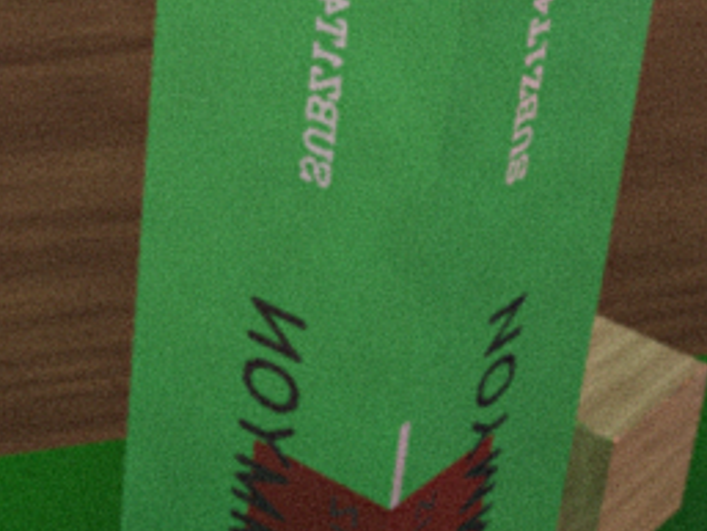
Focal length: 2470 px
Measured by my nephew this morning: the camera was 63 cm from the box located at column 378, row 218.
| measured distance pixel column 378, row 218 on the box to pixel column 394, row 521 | 9 cm. |
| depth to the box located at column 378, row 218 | 63 cm. |
